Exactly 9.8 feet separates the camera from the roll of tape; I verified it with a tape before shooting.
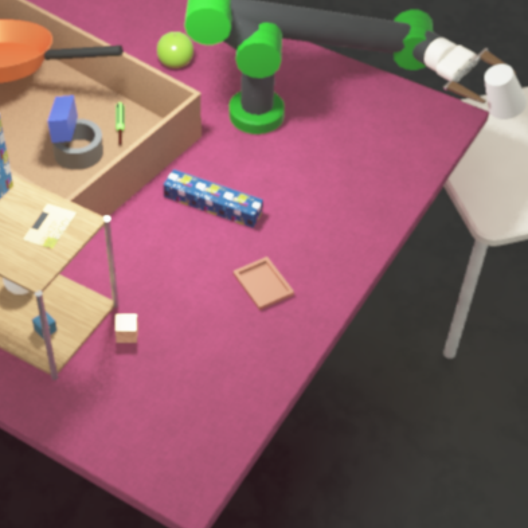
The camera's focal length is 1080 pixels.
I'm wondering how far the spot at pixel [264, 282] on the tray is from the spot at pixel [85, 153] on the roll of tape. About 2.1 feet
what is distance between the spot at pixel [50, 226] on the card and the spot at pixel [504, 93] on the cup About 4.4 feet
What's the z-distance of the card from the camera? About 8.1 feet
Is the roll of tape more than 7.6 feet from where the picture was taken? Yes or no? Yes
